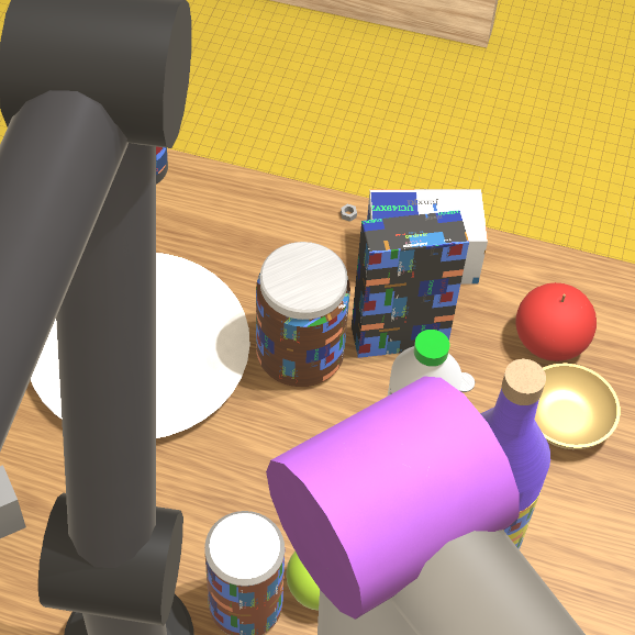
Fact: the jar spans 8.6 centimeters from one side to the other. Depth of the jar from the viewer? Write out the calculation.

True span ≈ 8.6 cm, as given
Opposite edges: (256, 314), (347, 314)
Span in pixels = 347 - 256 = 91 px
Focal length ≈ 1350 px
Depth = focal length · true span / span in pixels = 1350 · 8.6 / 91 = 127.6 cm
